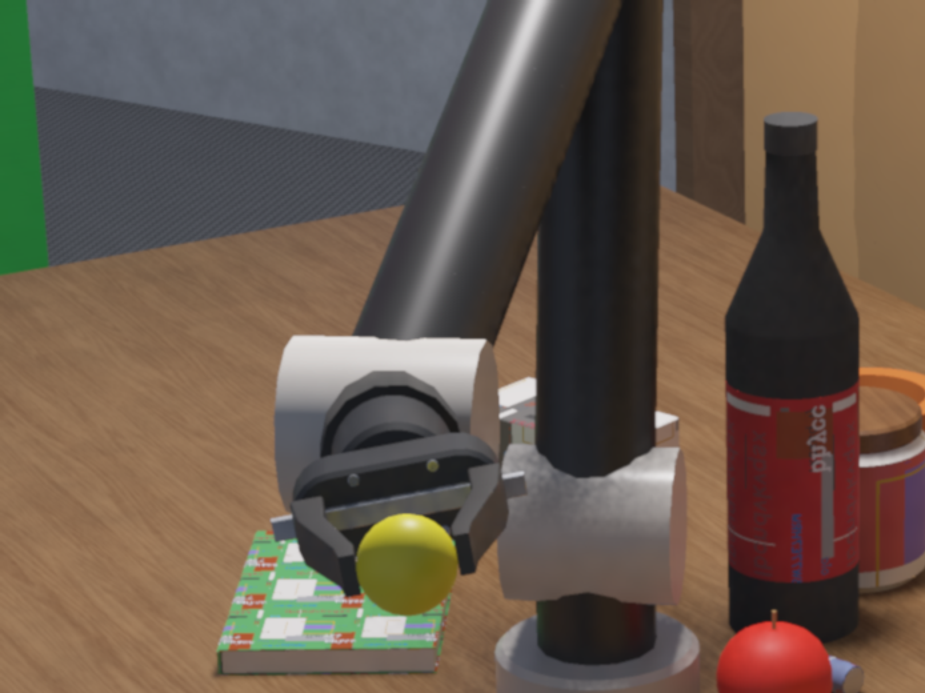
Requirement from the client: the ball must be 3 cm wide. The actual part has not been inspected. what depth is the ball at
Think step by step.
Physical size ≈ 3.9 cm
Edge pixels: (356, 565), (456, 565)
Size in the image = 456 - 356 = 100 px
Focal length ≈ 3570 px
Distance from the camera = focal length × physical size / size in the image = 3570 × 3.9 / 100 = 139.2 cm
